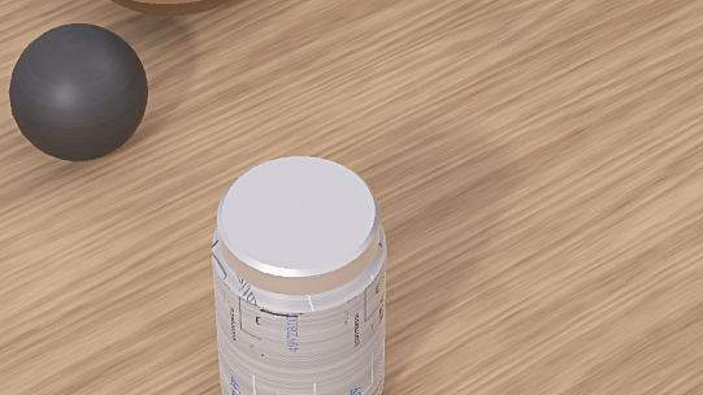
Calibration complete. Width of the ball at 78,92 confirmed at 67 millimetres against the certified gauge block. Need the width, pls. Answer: 67 millimetres
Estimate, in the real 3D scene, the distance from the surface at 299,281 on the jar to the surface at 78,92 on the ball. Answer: 203 millimetres
